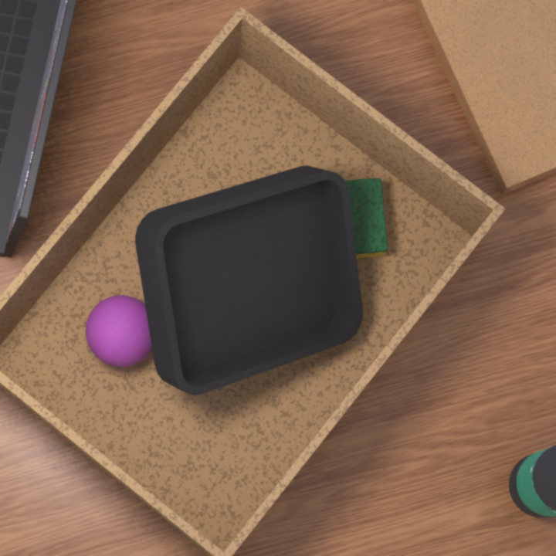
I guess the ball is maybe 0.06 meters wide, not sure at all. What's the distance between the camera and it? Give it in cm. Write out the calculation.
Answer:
Real size ≈ 5.7 cm
Edge pixels: (86, 336), (147, 326)
Size in the image = √((147 - 86)² + (336 - 326)²) = 62 px
Focal length ≈ 1710 px
Distance = focal length × real size / size in the image = 1710 × 5.7 / 62 = 157.2 cm
